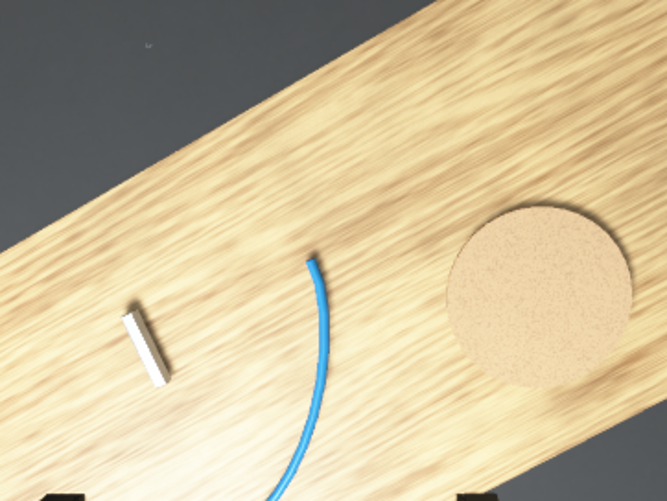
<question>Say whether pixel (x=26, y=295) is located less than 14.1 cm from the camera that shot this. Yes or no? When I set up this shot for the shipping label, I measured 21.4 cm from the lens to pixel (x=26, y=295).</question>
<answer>No.</answer>
